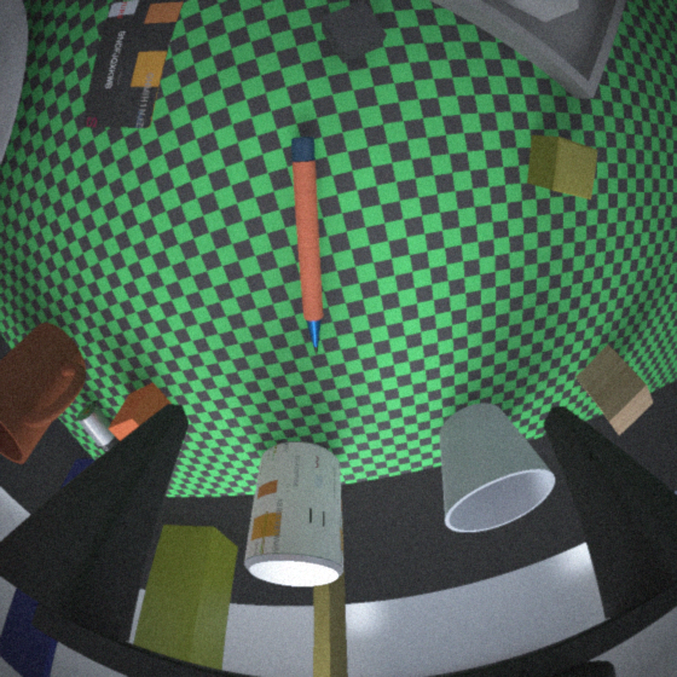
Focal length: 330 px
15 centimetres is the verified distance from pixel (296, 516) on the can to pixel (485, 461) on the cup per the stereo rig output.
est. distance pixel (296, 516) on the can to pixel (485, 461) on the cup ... 15 centimetres
